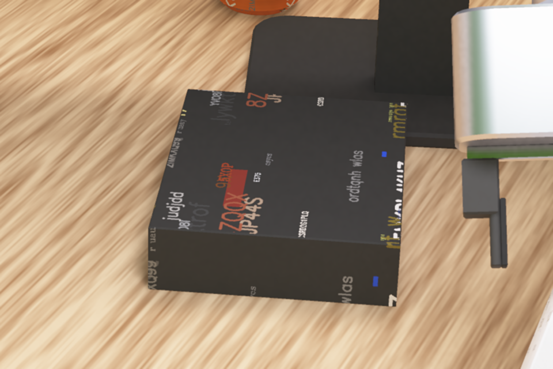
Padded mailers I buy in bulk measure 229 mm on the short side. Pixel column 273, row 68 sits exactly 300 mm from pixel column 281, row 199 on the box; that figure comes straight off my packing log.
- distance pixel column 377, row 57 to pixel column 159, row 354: 417 mm
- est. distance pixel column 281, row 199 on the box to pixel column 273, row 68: 300 mm
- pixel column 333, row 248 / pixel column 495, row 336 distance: 127 mm
